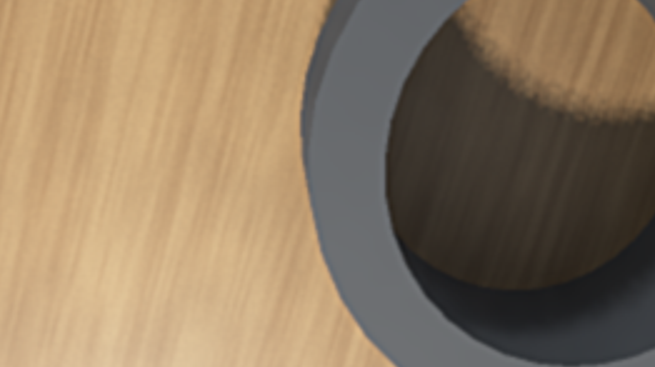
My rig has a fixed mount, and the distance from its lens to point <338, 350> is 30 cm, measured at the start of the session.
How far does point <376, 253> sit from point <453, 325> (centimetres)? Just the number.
2.7
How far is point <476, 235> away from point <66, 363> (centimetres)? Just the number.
12.6
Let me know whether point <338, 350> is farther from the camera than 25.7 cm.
yes
